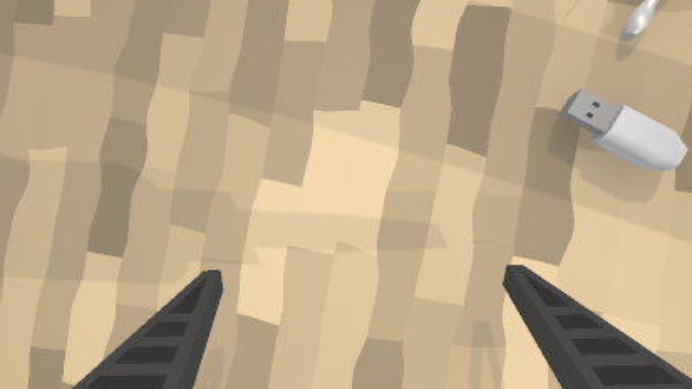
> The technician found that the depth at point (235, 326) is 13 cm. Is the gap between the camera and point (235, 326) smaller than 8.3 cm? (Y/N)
N
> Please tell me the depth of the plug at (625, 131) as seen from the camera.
11.4 cm
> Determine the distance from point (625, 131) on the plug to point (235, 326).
12.4 cm
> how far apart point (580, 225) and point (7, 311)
18.3 cm
